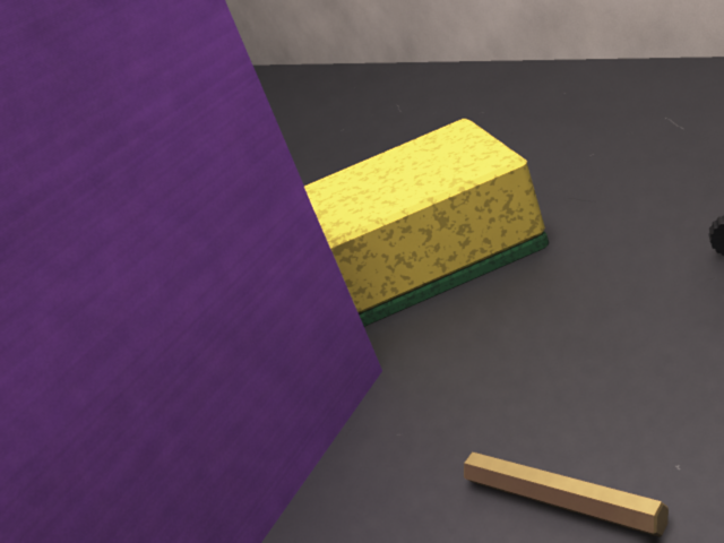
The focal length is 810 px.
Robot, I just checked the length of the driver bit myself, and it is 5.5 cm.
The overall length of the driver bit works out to 5.5 cm.
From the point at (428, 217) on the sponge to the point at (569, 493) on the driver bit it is 13 cm.
